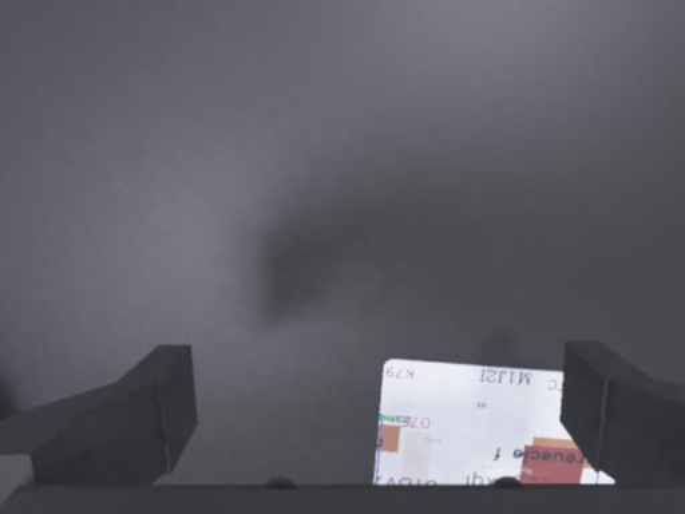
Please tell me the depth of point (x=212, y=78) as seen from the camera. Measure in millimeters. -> about 168 millimeters
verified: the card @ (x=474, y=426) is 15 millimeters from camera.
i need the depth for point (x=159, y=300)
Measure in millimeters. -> about 187 millimeters
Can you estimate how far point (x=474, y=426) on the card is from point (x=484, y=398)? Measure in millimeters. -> about 12 millimeters
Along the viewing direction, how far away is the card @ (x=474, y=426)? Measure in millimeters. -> About 193 millimeters, going by the photo. Is 15 millimeters a typo?
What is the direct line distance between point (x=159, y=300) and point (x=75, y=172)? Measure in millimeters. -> about 50 millimeters
